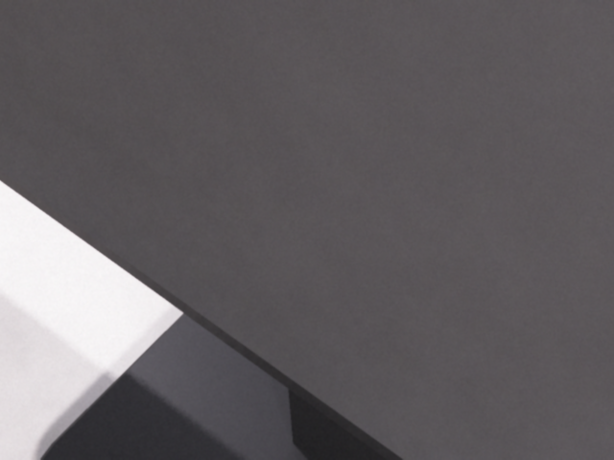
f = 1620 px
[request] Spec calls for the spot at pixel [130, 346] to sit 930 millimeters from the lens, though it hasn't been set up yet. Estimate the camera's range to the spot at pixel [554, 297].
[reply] It's about 445 millimeters away.
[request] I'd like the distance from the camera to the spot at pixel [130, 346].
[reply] It's roughly 738 millimeters from the lens.
